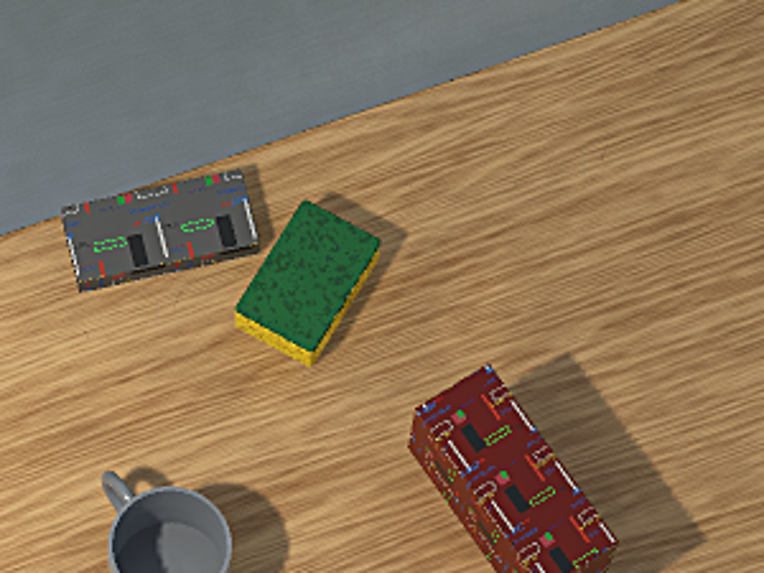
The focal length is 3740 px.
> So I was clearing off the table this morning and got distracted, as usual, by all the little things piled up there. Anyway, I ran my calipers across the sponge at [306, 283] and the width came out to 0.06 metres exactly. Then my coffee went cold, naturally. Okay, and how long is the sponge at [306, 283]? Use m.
0.09
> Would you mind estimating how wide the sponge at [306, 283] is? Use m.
0.06
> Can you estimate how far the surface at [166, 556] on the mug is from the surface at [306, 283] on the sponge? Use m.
0.19
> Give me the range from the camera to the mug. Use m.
2.27
